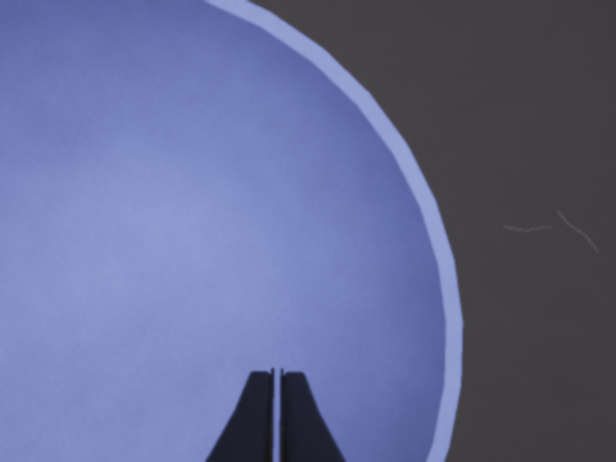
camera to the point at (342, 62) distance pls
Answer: 14.6 cm.
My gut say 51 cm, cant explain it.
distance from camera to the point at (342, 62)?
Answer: 14.6 cm.
